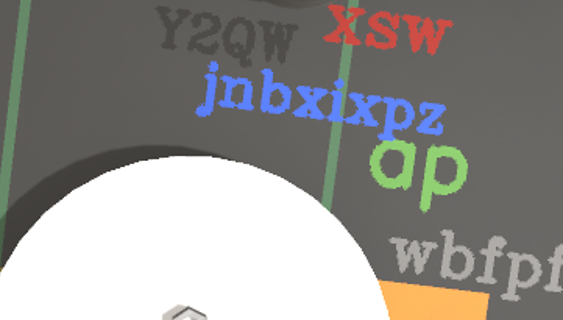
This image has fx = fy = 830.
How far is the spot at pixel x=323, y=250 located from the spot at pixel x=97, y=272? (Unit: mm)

83

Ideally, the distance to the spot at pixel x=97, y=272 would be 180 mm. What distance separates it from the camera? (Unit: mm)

299

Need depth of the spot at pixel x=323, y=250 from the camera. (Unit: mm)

302

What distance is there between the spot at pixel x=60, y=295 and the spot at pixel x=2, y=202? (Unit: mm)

42

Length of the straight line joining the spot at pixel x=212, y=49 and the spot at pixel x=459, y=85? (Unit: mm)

94

